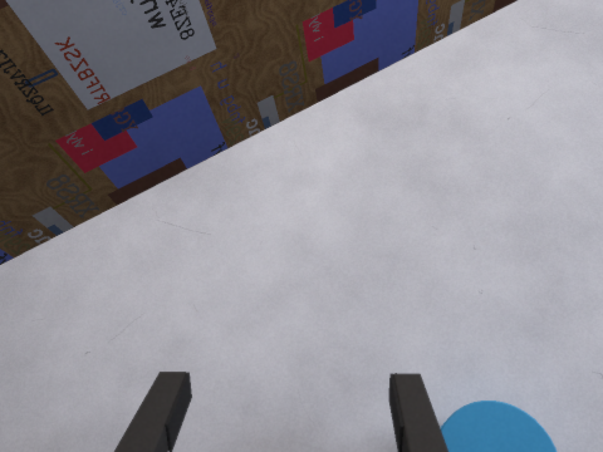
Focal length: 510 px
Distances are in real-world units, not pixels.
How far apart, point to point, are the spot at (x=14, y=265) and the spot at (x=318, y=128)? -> 14.6cm
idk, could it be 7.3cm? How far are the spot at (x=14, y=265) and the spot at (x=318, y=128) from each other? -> About 14.6cm.
